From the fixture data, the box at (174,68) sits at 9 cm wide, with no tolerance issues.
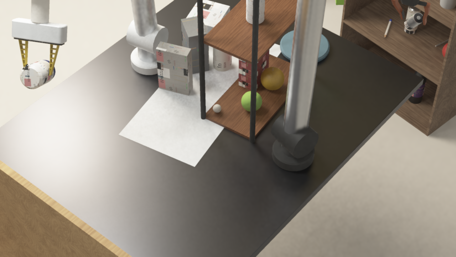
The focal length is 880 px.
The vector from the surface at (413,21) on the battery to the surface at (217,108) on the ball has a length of 51 cm.
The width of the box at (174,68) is 9 cm.
